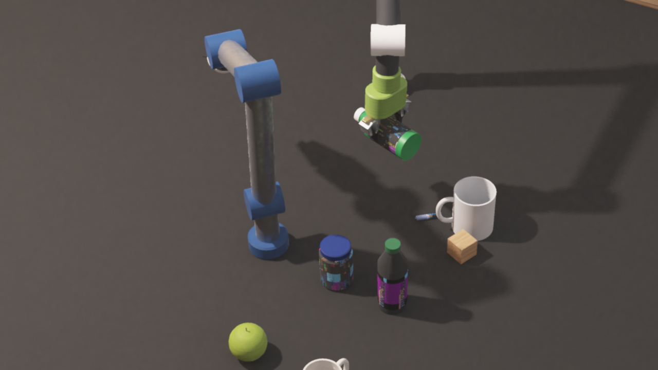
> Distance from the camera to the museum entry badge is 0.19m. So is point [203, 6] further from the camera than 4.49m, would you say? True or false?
false
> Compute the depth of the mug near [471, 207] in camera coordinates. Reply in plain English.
Somewhere near 2.39m.
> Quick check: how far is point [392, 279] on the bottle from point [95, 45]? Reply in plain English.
Straight line: 1.19m.
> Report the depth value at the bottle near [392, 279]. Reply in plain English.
Estimated at 2.25m.
